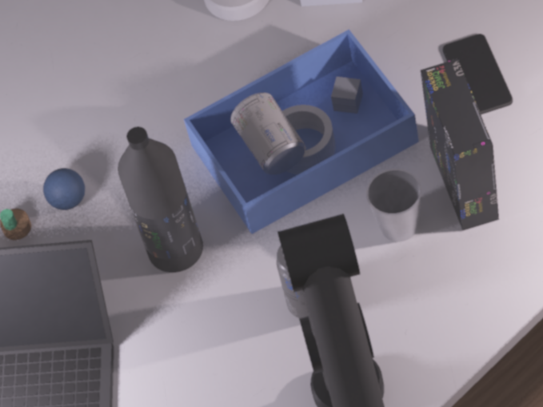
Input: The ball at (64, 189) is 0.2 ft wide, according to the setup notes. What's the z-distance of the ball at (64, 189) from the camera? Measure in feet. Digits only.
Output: 9.8
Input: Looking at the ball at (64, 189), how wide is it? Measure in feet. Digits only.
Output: 0.2
